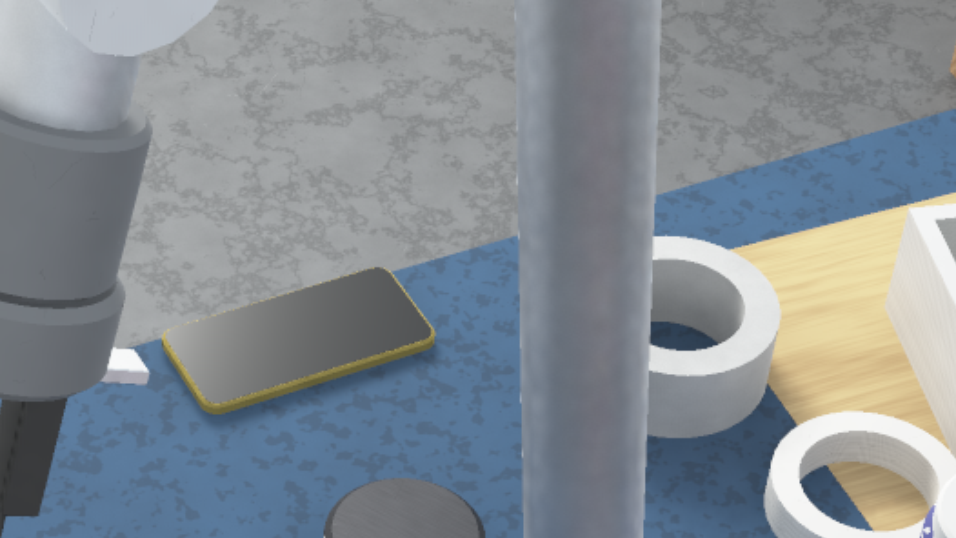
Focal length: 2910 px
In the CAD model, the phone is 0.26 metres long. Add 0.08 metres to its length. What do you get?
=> 0.34 metres
